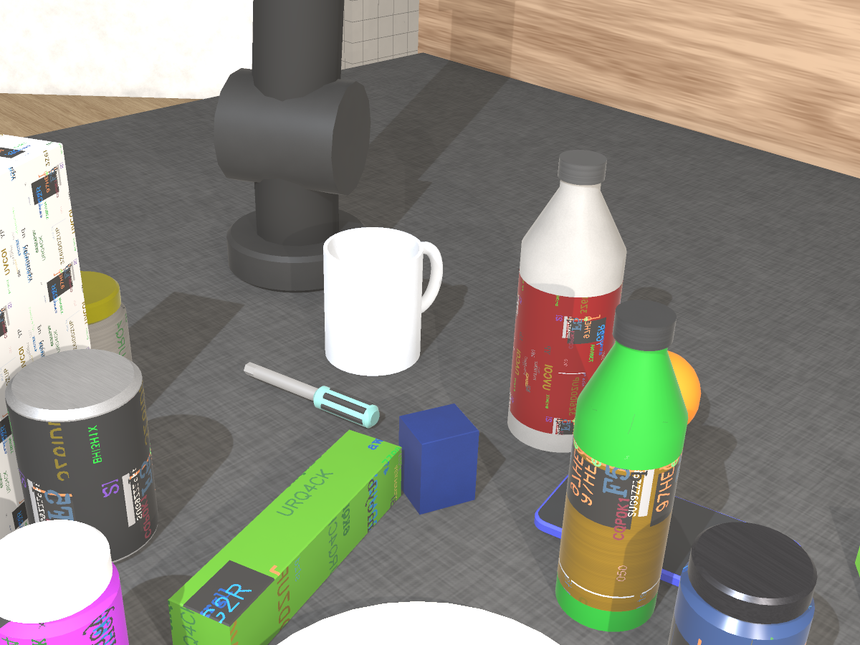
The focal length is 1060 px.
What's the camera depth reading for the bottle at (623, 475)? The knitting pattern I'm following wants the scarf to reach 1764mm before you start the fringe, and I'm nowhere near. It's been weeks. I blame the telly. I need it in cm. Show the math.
Real size ≈ 5.5 cm
Edges: (570, 458), (678, 472)
Size in pixels = √((678 - 570)² + (472 - 458)²) = 109 px
Depth = focal length · real size / size in pixels = 1060 · 5.5 / 109 = 53.5 cm
